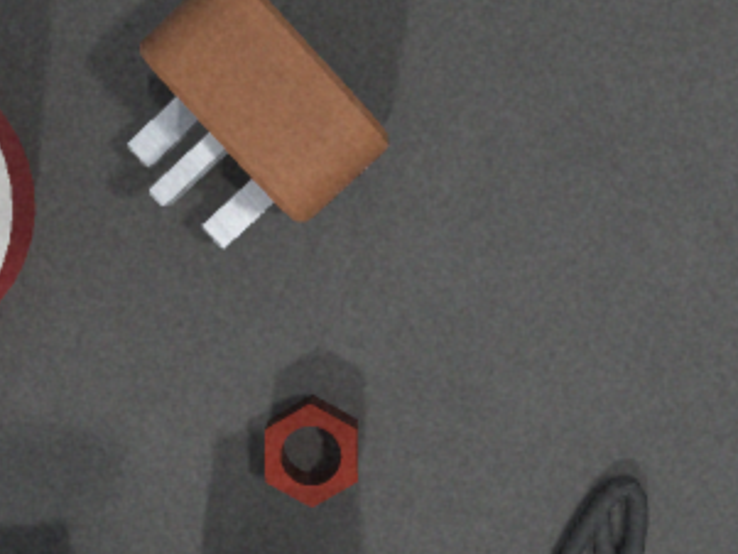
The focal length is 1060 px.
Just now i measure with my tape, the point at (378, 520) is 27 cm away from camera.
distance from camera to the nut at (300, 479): 26.1 cm.
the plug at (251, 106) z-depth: 21 cm.
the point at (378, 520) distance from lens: 27 cm.
